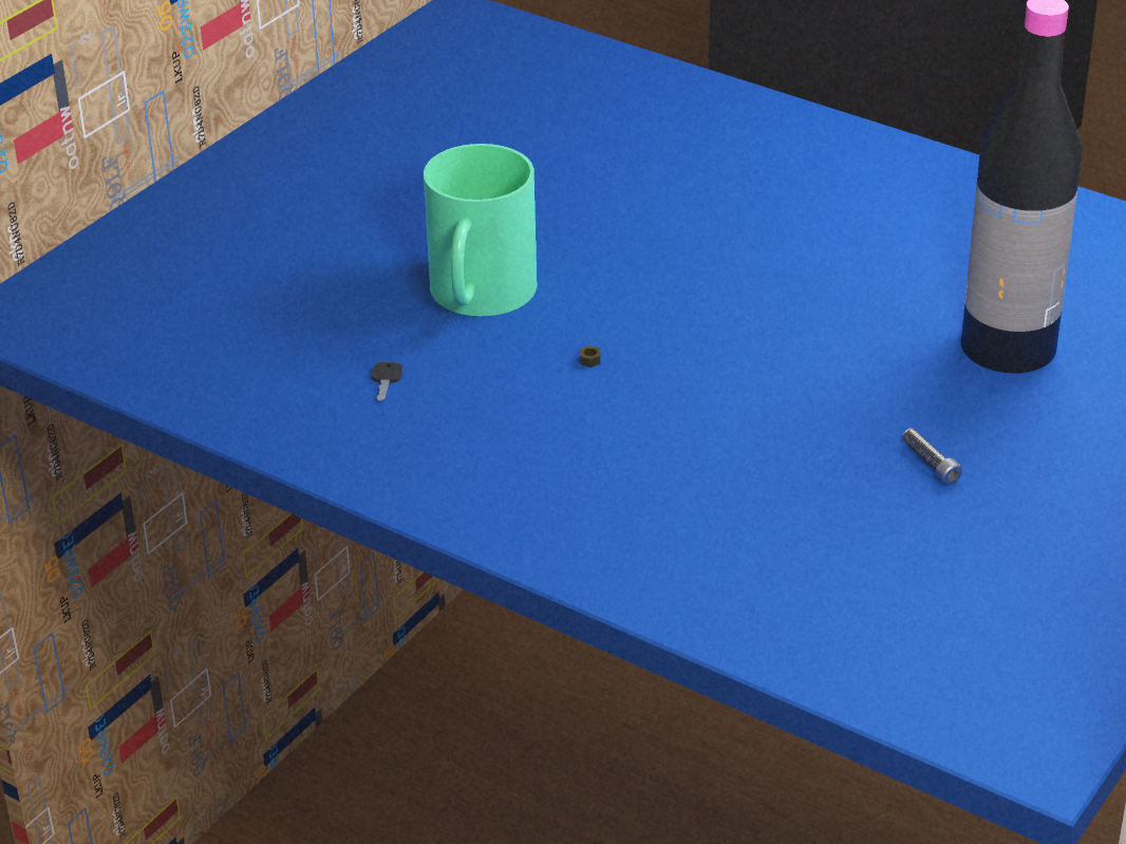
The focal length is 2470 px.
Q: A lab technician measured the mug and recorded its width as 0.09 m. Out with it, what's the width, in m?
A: 0.09 m
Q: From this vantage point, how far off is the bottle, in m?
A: 1.95 m
